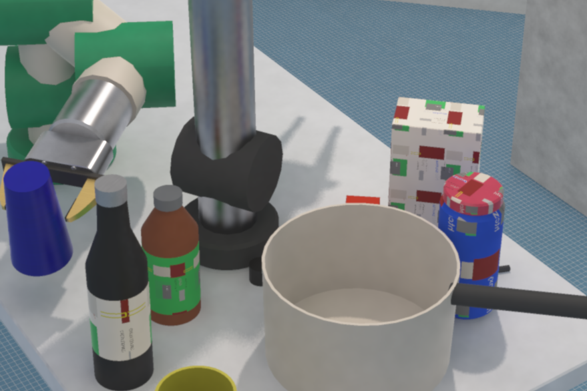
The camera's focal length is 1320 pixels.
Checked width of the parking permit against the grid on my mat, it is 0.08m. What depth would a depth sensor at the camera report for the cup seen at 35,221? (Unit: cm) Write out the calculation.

Actual size ≈ 5.5 cm
Edges: (8, 226), (61, 210)
Size in pixels = √((61 - 8)² + (226 - 210)²) = 55 px
Distance from the camera = focal length · actual size / size in pixels = 1320 · 5.5 / 55 = 132.0 cm
